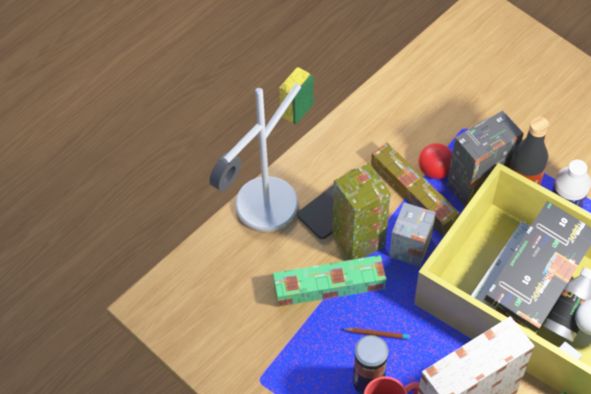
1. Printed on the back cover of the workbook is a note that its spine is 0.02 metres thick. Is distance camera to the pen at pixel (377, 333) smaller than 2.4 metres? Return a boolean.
True
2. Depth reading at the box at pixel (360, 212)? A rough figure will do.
2 metres
